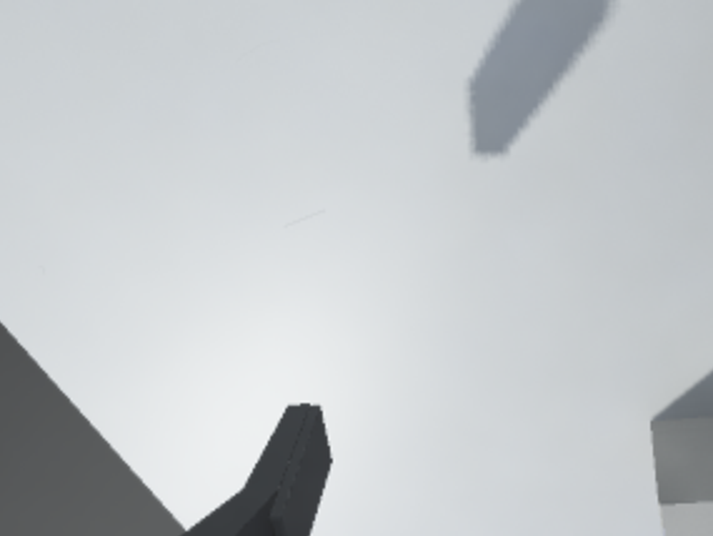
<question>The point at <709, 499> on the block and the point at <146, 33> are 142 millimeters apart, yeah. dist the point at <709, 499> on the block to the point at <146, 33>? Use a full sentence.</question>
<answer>Between the point at <709, 499> on the block and the point at <146, 33>, the distance is 142 millimeters.</answer>
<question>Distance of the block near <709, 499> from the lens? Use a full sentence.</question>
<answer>The block near <709, 499> is at a depth of 144 millimeters.</answer>
